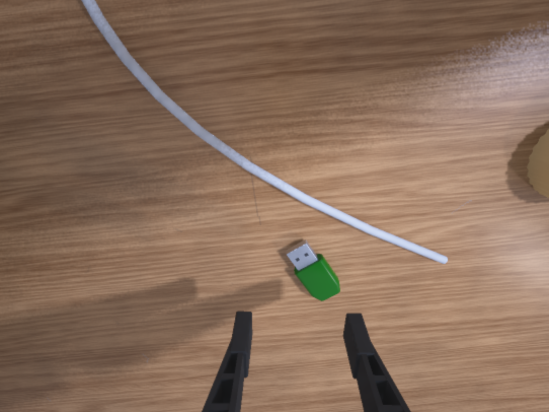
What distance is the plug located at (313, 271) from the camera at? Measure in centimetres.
Approx. 15.5 centimetres
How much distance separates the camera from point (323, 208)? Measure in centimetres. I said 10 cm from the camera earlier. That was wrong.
Approx. 14.4 centimetres
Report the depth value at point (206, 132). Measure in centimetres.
Approx. 13.1 centimetres
